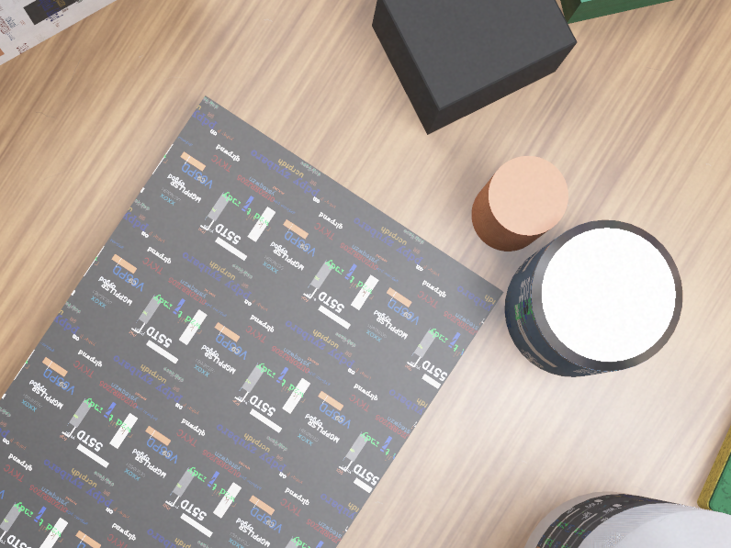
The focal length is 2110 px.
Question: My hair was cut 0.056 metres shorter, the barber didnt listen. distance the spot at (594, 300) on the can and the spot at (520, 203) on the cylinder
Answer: They're about 0.063 metres apart.

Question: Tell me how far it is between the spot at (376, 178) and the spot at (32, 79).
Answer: Straight line: 0.178 metres.

